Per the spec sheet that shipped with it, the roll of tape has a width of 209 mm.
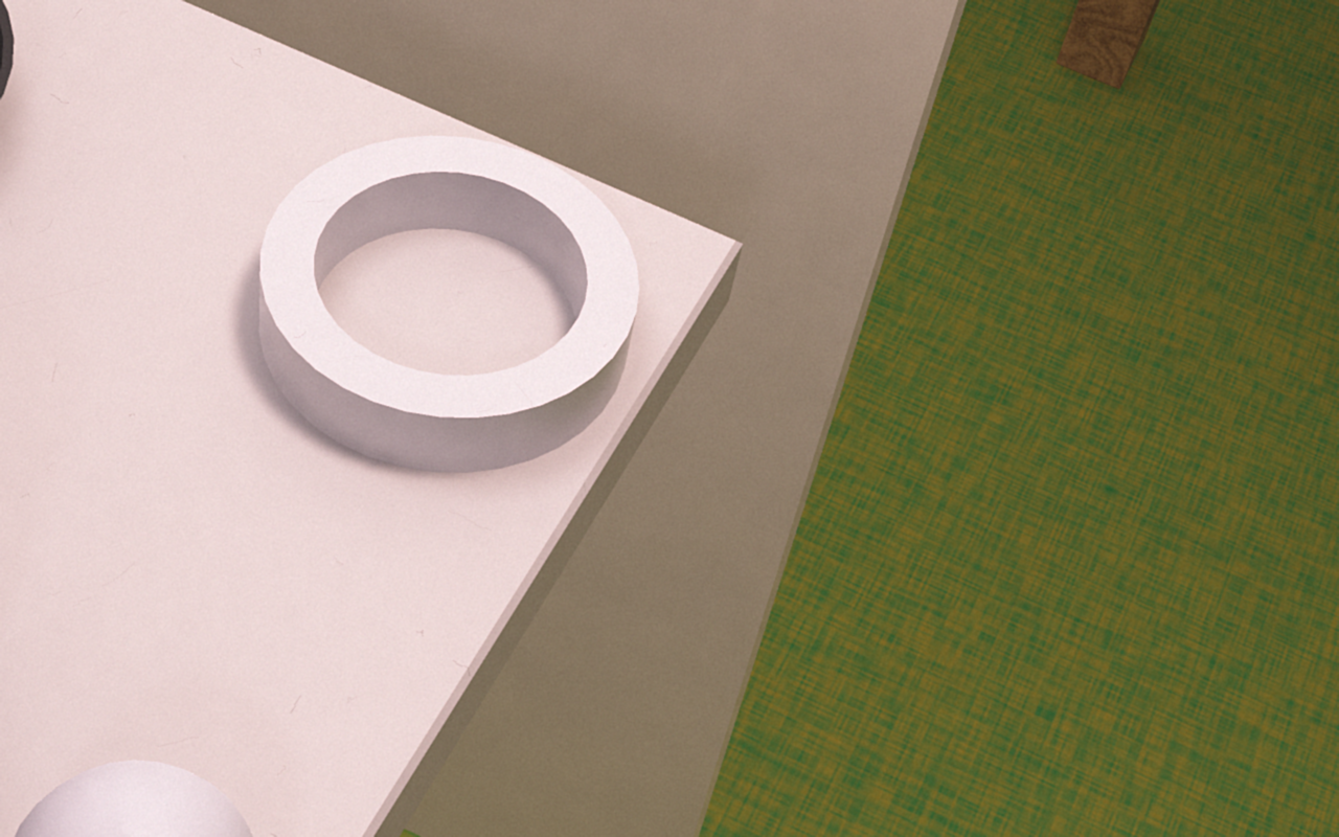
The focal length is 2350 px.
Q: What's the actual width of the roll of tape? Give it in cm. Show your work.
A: Physical span = 20.9 cm, as given
So the width is 20.9 cm.
